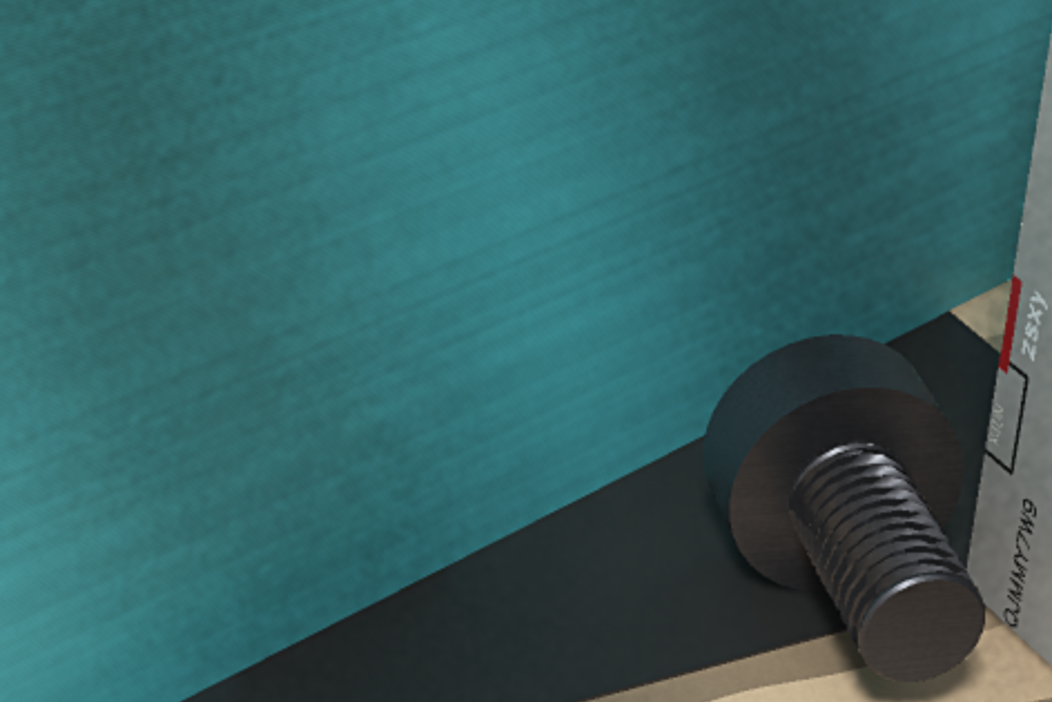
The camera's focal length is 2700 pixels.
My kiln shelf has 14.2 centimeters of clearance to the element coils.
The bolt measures 3.6 centimeters across.
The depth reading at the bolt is 40.4 centimeters.
